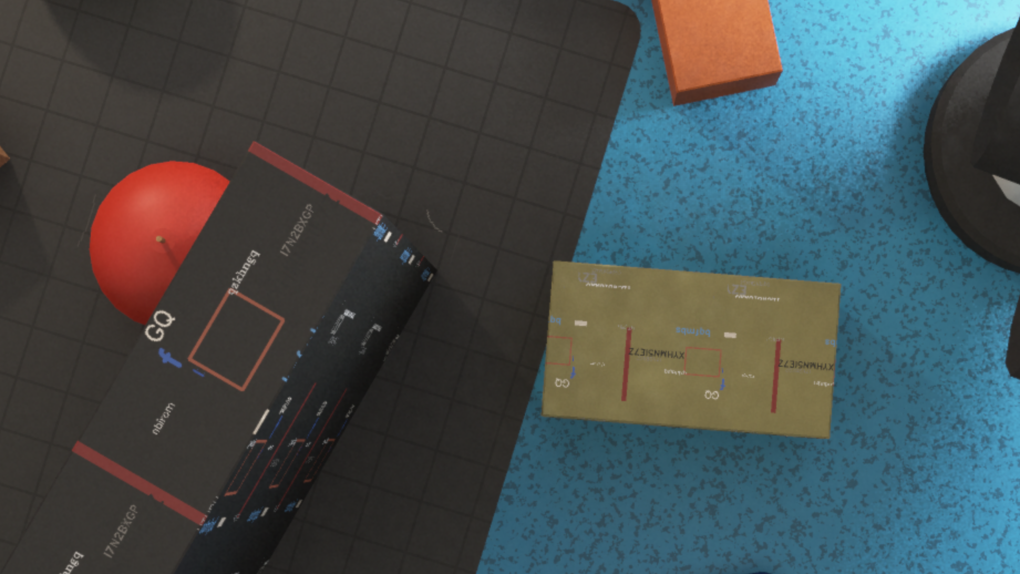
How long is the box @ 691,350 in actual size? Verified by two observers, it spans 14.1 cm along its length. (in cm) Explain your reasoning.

True span ~ 14.1 cm (your figure)
No estimate is needed, so the answer is 14.1 cm.
